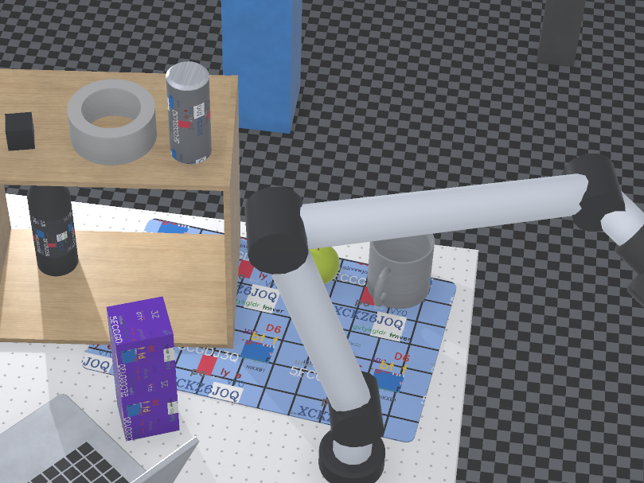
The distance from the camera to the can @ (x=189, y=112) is 2 m.
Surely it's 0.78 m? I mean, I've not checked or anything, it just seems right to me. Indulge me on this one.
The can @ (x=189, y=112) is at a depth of 2 m.
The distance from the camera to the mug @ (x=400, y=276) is 2.29 m.
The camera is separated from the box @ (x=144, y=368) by 2.06 m.
